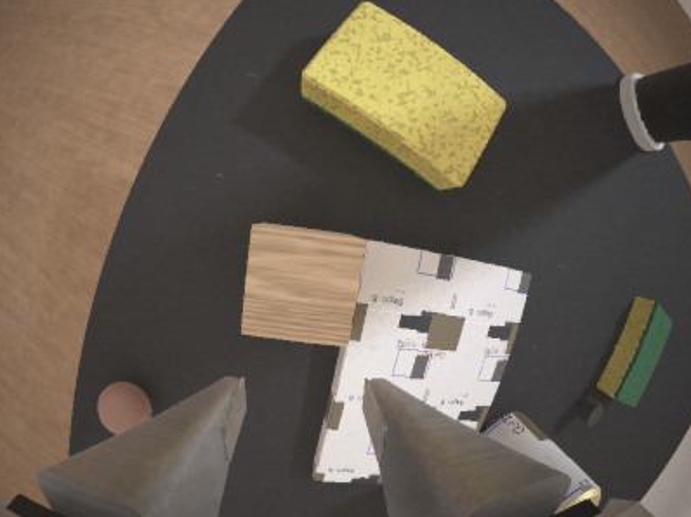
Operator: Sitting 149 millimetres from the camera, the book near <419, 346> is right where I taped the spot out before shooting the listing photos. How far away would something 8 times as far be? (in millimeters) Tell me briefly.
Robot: That would be 1192 millimetres.
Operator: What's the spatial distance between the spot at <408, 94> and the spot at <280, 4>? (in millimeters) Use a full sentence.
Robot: Measured in 3D, the distance from the spot at <408, 94> to the spot at <280, 4> is 91 millimetres.
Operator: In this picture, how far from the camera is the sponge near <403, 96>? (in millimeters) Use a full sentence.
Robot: The range from the camera to the sponge near <403, 96> is 119 millimetres.
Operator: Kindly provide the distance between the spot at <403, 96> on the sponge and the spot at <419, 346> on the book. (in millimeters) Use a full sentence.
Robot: A straight line from the spot at <403, 96> on the sponge to the spot at <419, 346> on the book would be 114 millimetres long.
